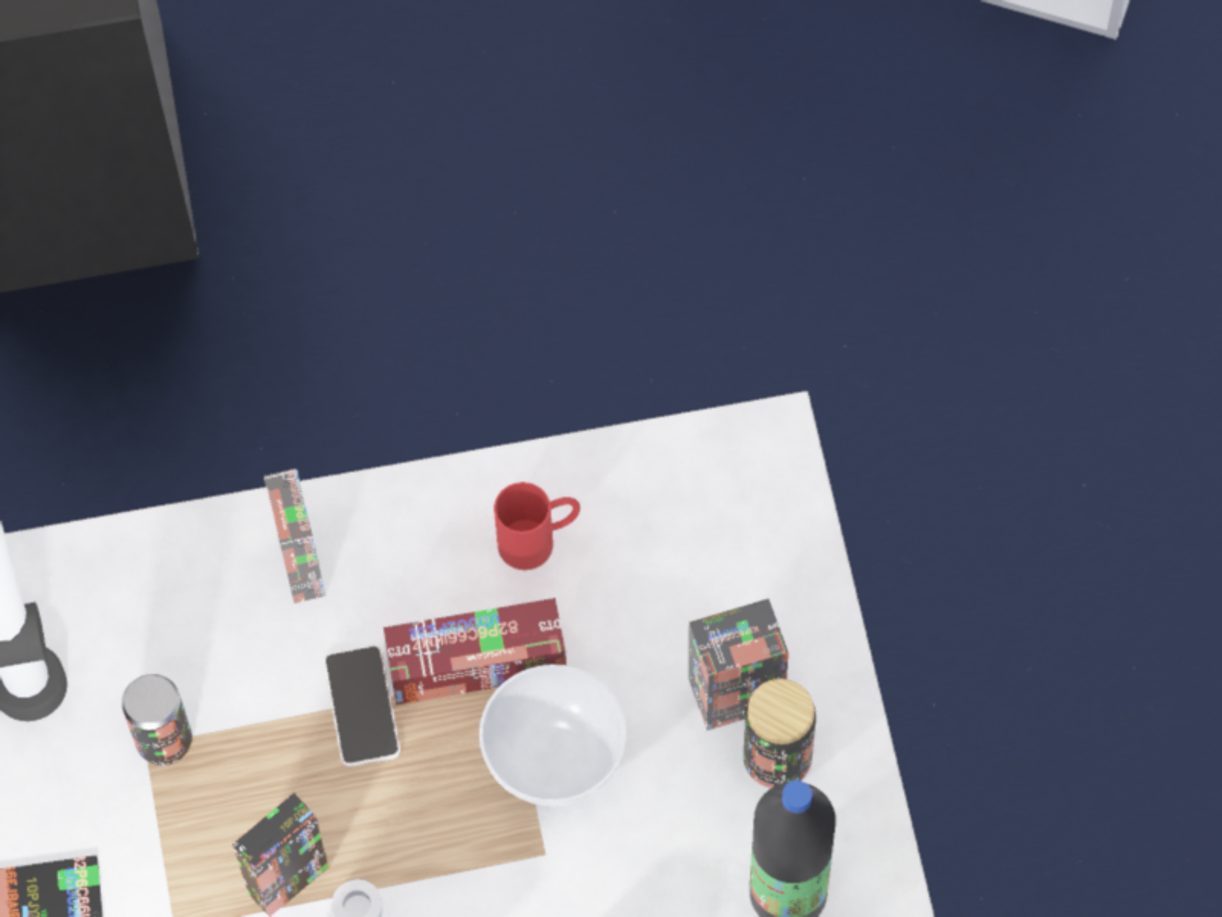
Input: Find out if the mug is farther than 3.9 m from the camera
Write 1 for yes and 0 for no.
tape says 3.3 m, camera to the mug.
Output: 0
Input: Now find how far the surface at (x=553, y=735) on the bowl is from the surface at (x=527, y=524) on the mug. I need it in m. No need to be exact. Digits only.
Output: 0.2
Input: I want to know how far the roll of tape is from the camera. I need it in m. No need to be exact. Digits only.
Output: 3.1
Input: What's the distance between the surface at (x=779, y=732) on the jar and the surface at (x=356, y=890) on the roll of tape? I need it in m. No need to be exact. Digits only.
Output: 0.4
